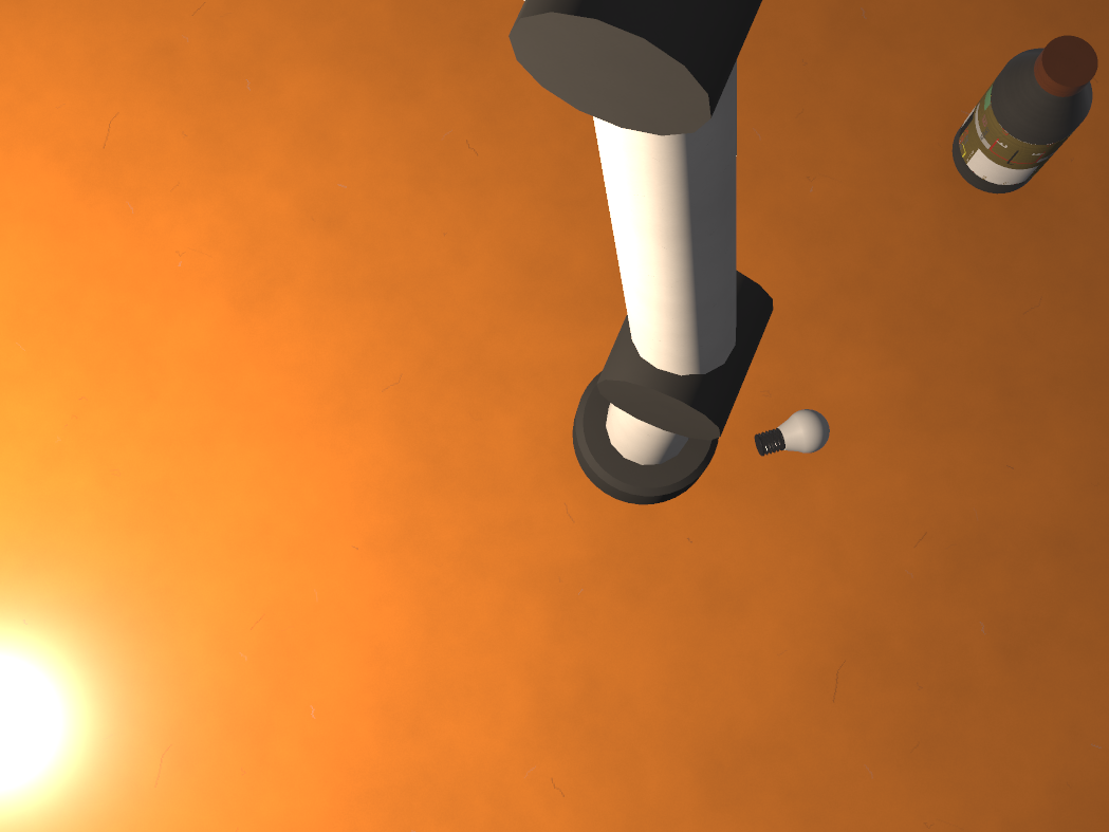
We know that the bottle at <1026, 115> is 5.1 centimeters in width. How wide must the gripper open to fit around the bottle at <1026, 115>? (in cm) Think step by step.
Real size = 5.1 cm (as stated)
No estimate is needed, so the answer is 5.1 cm.
